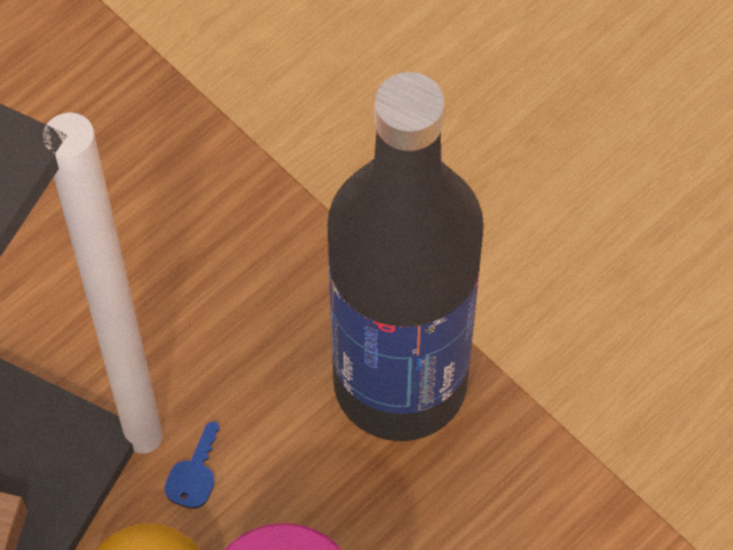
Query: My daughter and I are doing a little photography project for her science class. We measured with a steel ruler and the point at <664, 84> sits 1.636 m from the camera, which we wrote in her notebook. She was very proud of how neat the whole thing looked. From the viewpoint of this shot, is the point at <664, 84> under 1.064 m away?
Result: Nope.
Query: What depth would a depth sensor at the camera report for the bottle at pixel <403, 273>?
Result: About 0.751 m.
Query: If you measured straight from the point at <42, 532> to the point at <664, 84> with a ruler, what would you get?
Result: About 0.896 m.
